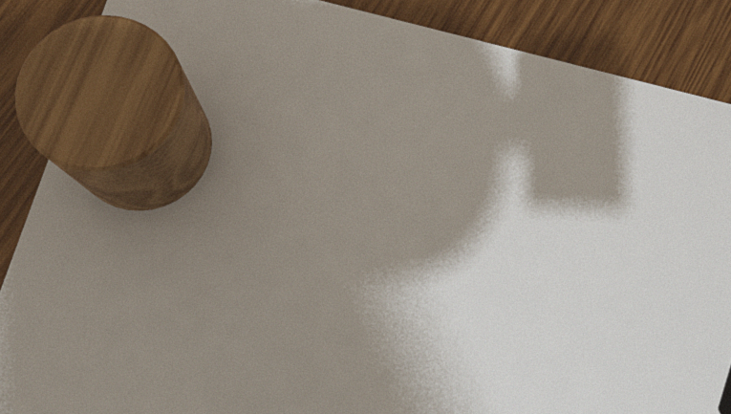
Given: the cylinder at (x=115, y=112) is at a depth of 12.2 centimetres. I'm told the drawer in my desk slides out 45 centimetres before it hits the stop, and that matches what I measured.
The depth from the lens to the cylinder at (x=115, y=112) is 12.2 centimetres.
